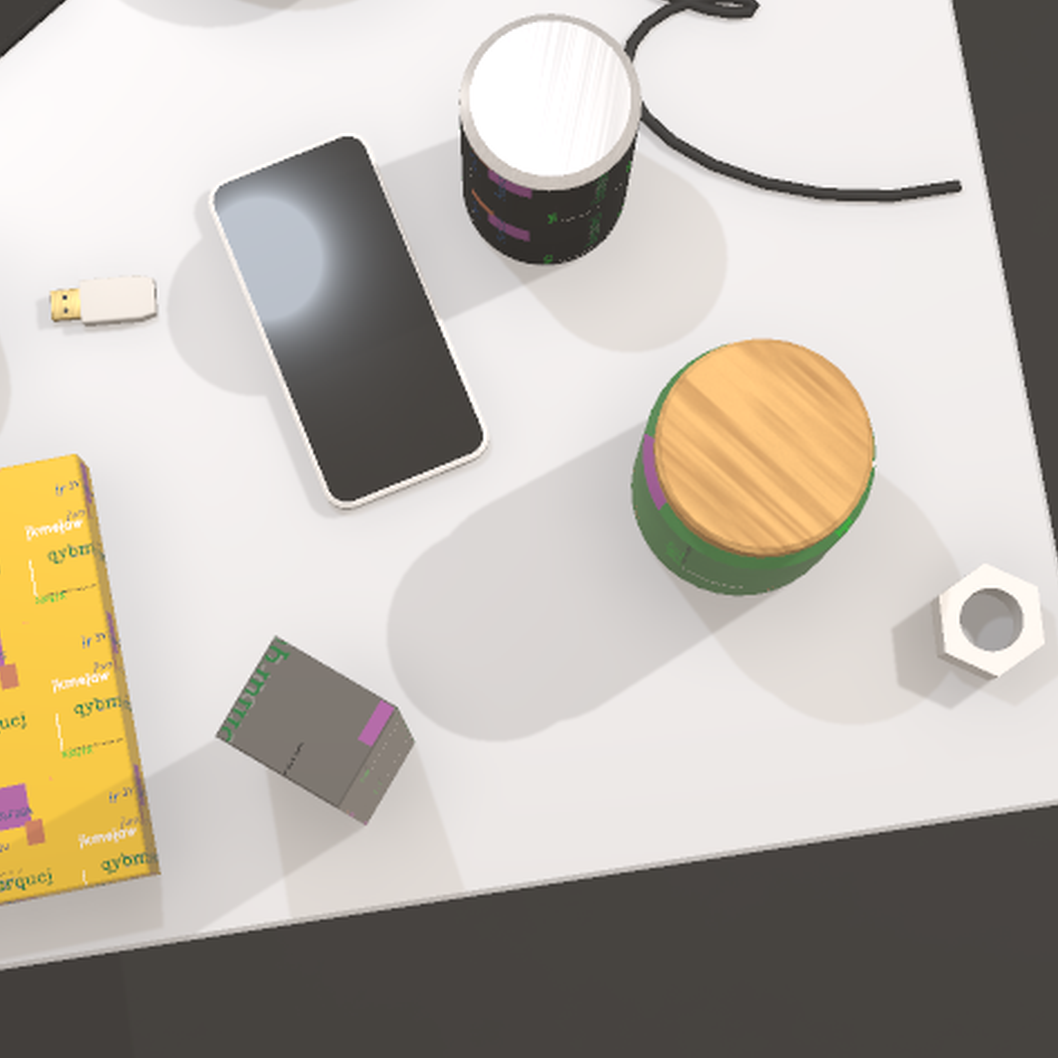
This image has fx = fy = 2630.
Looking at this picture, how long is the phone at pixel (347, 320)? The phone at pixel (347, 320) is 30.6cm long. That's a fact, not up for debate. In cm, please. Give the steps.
Physical size = 30.6 cm (given)
Answer: 30.6 cm
